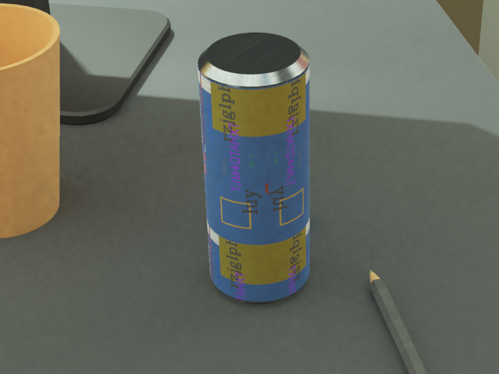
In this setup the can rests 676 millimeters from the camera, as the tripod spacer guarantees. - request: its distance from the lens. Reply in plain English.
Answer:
The can has a depth from the camera of 676 millimeters.
